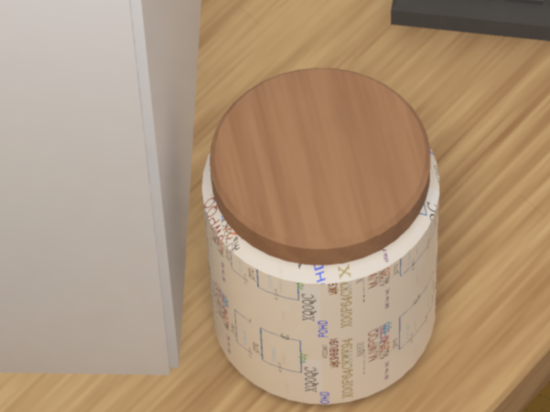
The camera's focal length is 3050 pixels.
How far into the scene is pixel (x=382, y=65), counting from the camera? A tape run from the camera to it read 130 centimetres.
130 centimetres

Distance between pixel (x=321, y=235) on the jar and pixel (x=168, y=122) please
7.8 centimetres

